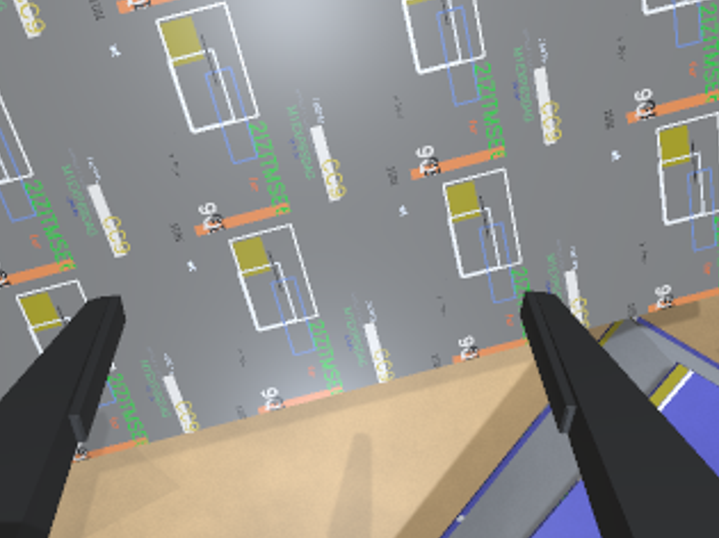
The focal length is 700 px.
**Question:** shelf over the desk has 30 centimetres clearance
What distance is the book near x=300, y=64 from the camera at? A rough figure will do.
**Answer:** 16 centimetres

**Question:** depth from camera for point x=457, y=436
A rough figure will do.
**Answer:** 23 centimetres

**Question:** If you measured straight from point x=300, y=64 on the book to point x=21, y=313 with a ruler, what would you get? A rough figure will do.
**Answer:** 9 centimetres

